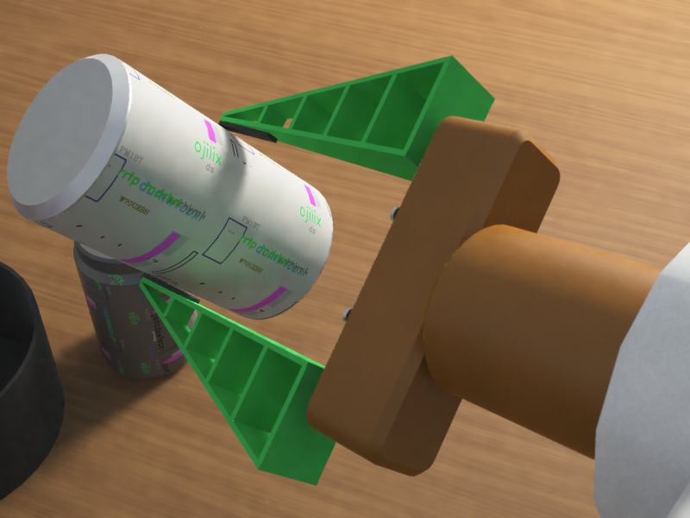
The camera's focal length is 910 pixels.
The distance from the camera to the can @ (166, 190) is 13 inches.
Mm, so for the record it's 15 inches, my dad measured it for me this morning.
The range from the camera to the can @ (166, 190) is 15 inches.
